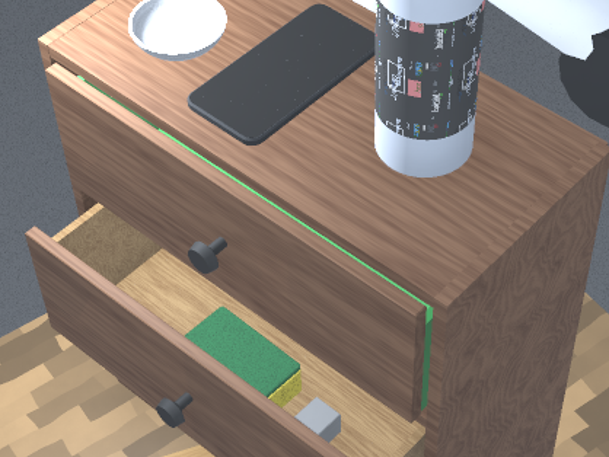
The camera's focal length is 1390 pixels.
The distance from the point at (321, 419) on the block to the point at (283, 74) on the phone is 31.8 cm.
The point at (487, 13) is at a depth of 285 cm.
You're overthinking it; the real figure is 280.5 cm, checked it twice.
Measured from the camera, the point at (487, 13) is 280.5 cm away.
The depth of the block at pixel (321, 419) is 121.8 cm.
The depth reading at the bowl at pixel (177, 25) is 115.2 cm.
